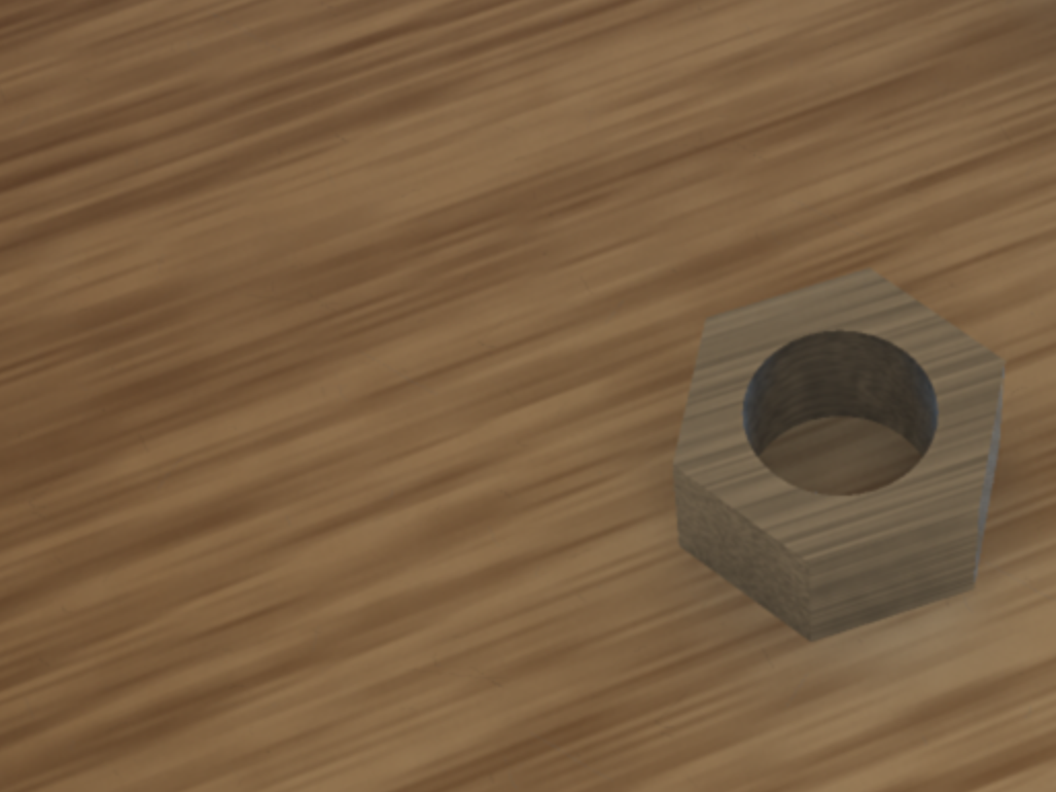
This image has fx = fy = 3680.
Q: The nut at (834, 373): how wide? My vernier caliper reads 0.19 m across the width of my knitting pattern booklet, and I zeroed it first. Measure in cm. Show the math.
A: Distance from the camera ≈ 38.1 cm
Edges: (681, 427), (990, 480)
Apparent span = √((990 - 681)² + (480 - 427)²) = 314 px
Actual span = distance from the camera · apparent span / focal length = 38.1 · 314 / 3680 = 3.3 cm
